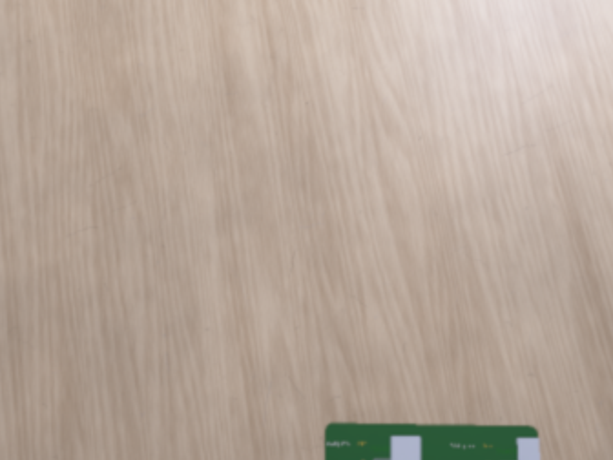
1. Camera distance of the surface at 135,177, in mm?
393 millimeters.
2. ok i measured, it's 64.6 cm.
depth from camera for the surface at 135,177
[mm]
646 millimeters.
